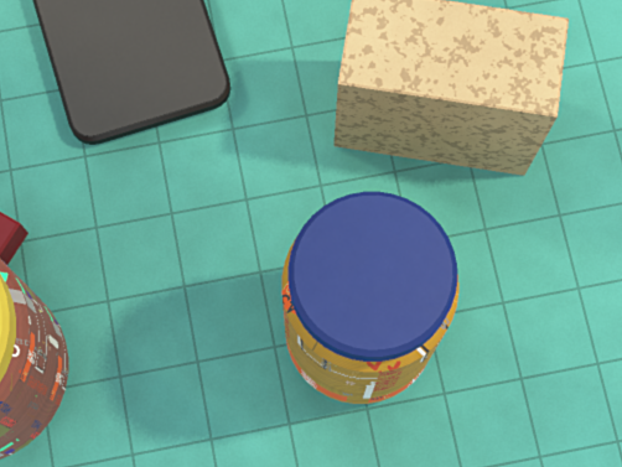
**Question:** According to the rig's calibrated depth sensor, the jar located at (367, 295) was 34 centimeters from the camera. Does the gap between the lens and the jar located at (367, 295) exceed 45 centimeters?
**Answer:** nope

